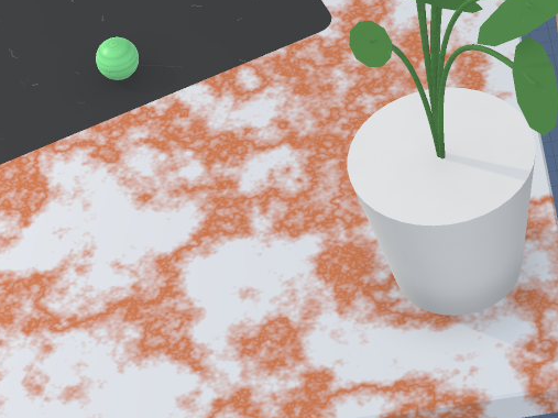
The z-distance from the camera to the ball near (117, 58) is 2.29 m.
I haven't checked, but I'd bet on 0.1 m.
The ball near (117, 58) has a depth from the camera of 2.29 m.
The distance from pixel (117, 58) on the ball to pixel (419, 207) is 0.39 m.
